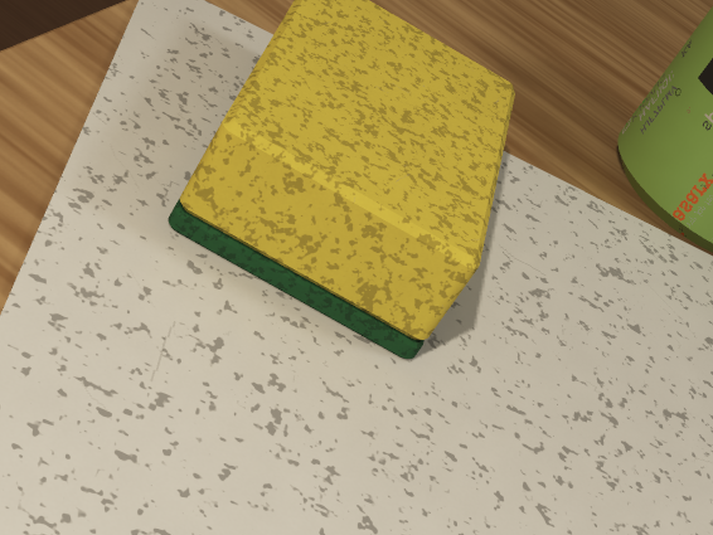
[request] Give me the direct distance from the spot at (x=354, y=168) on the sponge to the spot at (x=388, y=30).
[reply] The spot at (x=354, y=168) on the sponge and the spot at (x=388, y=30) are 3.3 in apart.
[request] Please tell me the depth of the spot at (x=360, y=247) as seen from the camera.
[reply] The range from the camera to the spot at (x=360, y=247) is 14.5 in.
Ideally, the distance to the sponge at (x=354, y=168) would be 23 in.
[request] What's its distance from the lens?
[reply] The distance between the lens and the sponge at (x=354, y=168) is 14.5 in.
